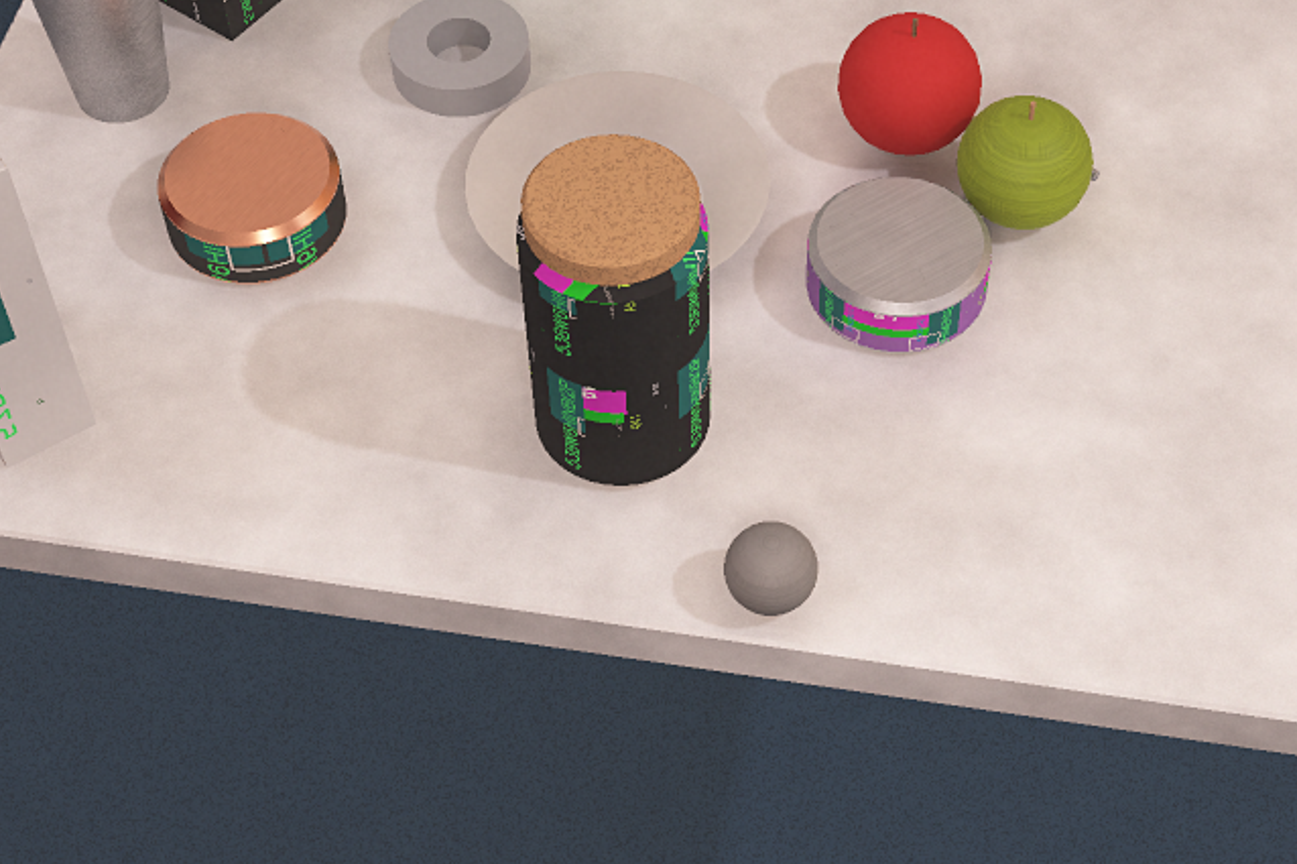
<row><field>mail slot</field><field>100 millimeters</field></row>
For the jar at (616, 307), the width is 75 millimeters.
